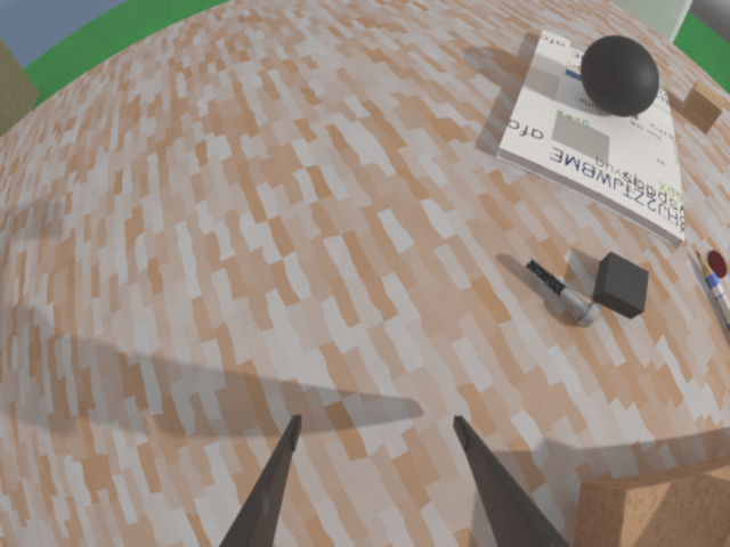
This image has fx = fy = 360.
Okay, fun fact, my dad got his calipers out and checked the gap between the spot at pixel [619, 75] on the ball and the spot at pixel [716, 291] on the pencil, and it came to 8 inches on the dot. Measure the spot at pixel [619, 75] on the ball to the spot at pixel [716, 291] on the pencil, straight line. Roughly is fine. 8 inches, as you mentioned.
